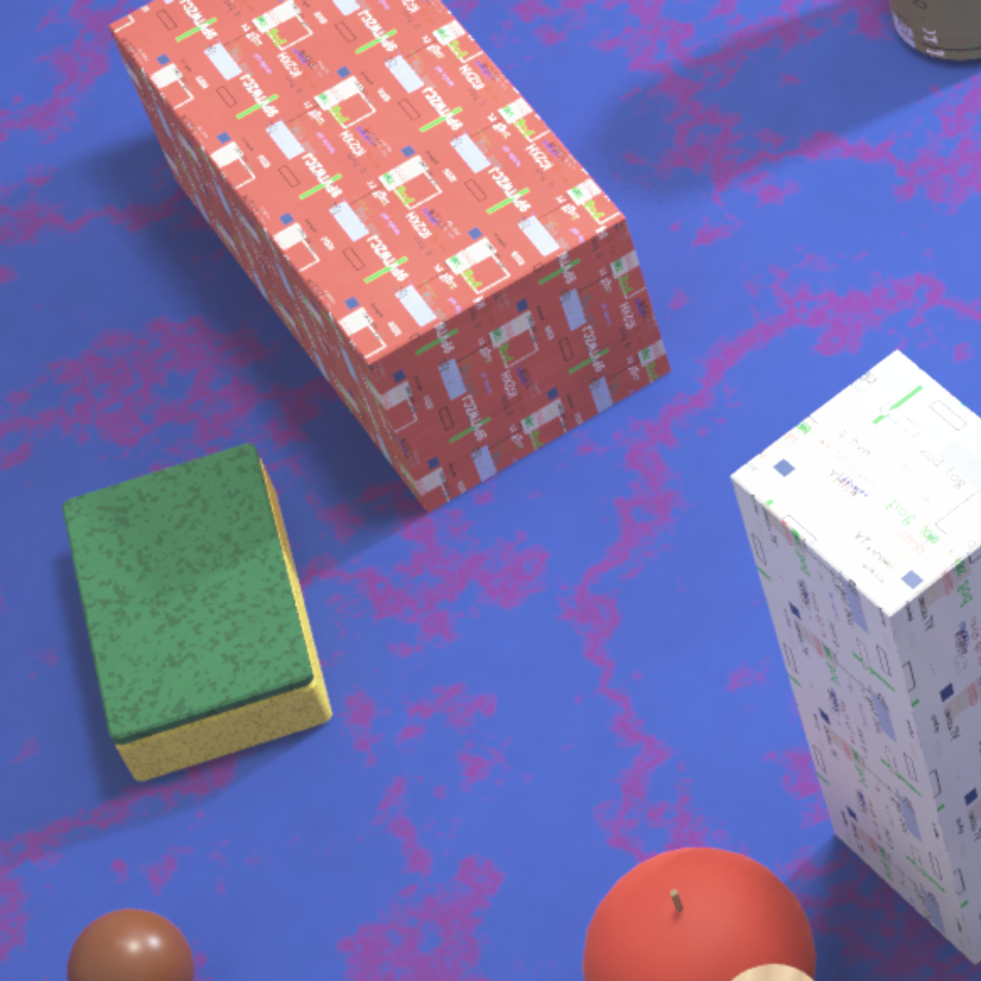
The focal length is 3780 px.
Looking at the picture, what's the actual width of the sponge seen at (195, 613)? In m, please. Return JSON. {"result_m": 0.077}
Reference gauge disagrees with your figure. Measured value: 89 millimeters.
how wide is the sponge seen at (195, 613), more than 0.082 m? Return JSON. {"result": true}
